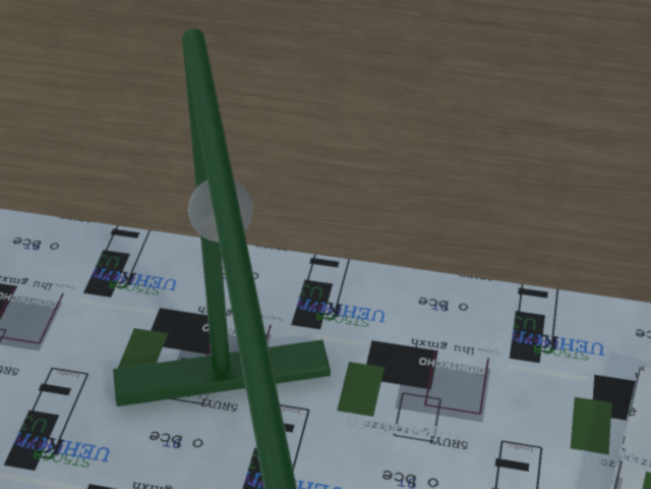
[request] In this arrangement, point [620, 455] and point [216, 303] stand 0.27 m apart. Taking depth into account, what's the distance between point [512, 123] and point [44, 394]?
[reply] It comes to 1.322 m.
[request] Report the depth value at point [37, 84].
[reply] That's 2.131 m.
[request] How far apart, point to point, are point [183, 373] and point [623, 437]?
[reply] 0.291 m
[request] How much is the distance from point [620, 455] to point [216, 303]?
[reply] 0.27 m, going by the figure you gave.
